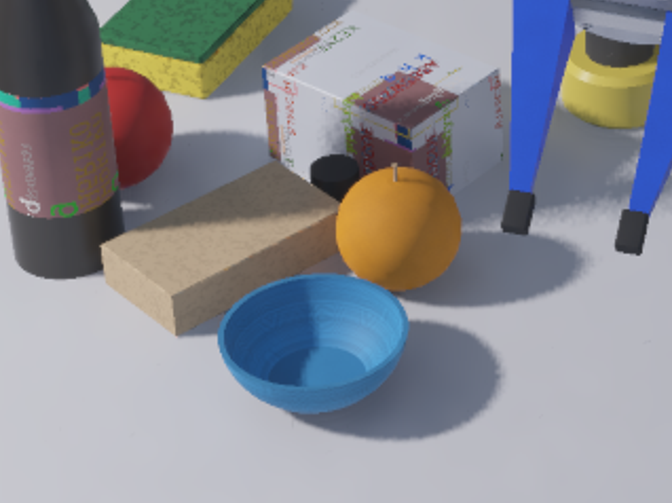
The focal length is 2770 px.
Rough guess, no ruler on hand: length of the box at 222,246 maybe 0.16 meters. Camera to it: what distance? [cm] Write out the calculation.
Actual span ~ 12.1 cm
Endpoints: (125, 297), (329, 195)
Span in pixels = sqrt((329 - 125)**2 + (297 - 195)**2) = 228 px
Distance = focal length * actual span / span in pixels = 2770 * 12.1 / 228 = 147.0 cm
